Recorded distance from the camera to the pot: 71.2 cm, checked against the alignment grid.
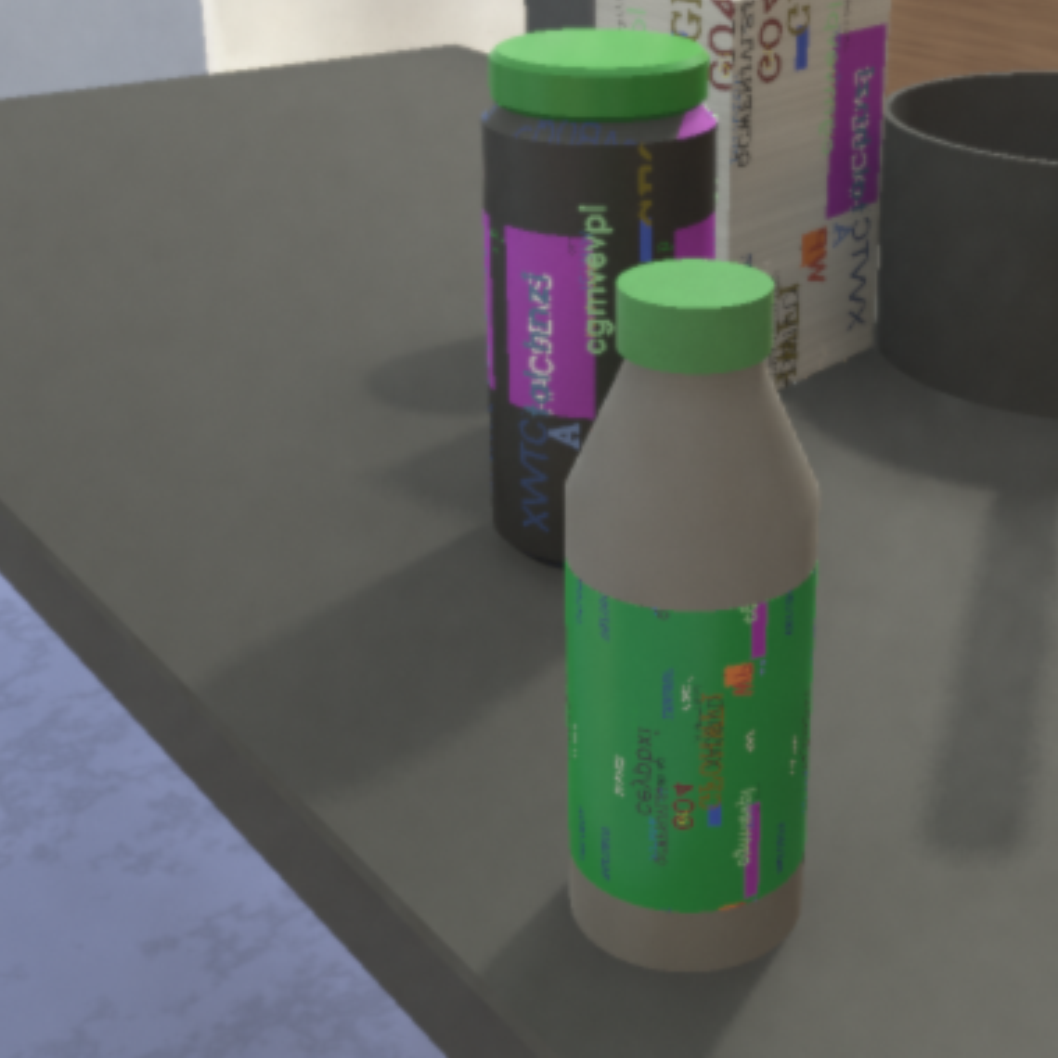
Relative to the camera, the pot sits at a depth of 71.2 cm.
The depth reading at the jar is 54.6 cm.
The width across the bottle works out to 5.4 cm.
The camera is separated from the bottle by 37.9 cm.
